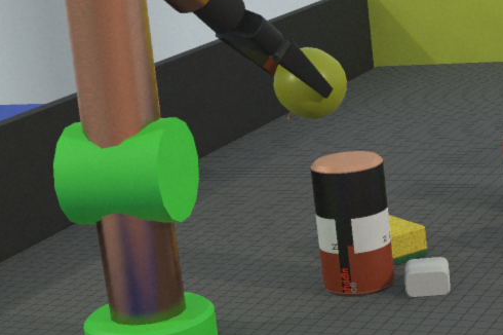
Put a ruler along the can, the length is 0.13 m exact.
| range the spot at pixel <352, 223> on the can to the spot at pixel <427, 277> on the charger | 0.08 m. |
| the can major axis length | 0.13 m. |
